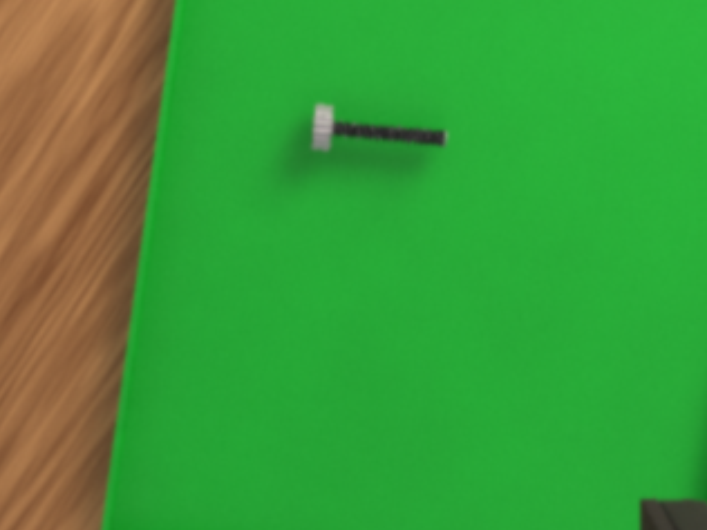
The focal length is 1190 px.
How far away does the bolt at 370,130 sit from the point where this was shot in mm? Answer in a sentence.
The z-distance from the camera to the bolt at 370,130 is 371 mm.
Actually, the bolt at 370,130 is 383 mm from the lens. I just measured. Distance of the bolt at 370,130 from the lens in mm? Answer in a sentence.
The bolt at 370,130 has a depth from the camera of 383 mm.
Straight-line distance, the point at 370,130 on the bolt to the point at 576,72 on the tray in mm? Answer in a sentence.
A string stretched from the point at 370,130 on the bolt to the point at 576,72 on the tray would measure 72 mm.
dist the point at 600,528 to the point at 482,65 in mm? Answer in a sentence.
The Euclidean distance from the point at 600,528 to the point at 482,65 measures 169 mm.
